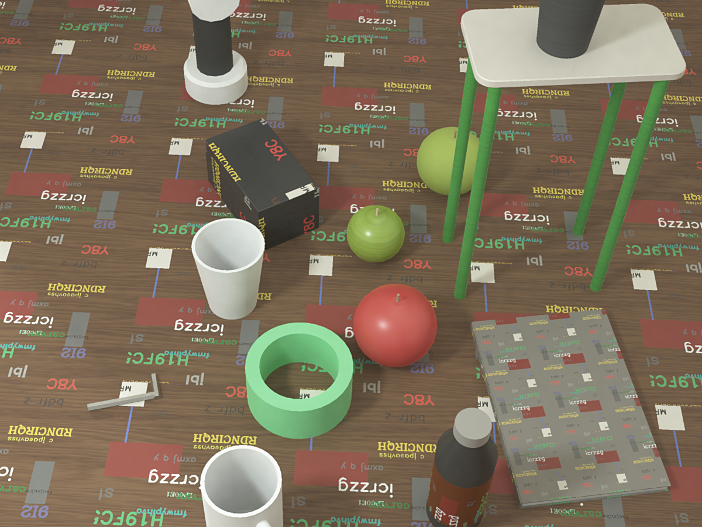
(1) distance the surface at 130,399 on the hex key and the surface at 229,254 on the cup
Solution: Approximately 7.1 inches.
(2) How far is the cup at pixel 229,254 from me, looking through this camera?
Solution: Approximately 44 inches.
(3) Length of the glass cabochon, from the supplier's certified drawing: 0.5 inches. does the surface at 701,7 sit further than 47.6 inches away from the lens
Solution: Yes.
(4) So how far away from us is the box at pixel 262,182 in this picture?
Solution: Approximately 45.5 inches.
